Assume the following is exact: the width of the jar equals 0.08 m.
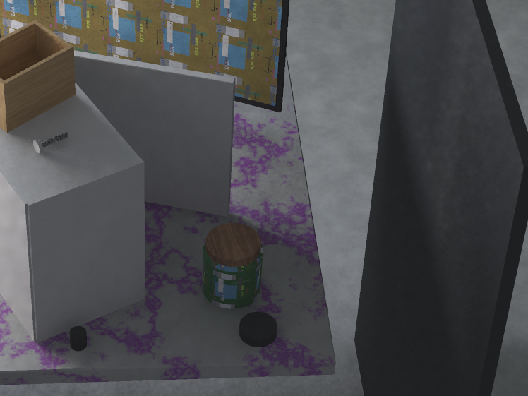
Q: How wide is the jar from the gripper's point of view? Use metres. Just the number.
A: 0.08
